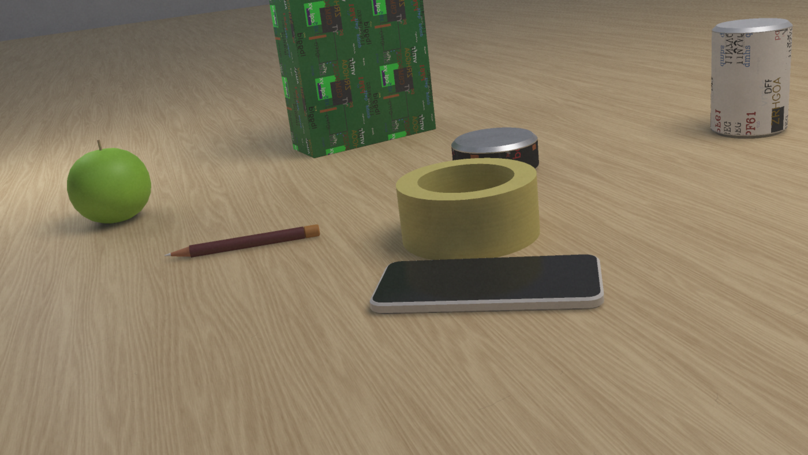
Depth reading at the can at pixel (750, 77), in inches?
31
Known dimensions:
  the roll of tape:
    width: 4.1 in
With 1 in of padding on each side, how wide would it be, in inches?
6.1
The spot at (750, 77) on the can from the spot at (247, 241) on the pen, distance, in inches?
19.8
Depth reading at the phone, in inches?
20.7
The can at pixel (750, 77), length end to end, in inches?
4.6
